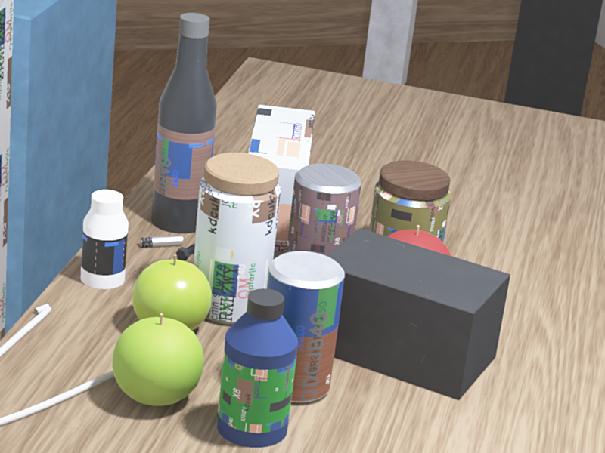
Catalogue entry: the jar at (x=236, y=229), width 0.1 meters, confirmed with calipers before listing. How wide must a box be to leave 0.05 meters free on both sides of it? It works out to 0.2 meters.
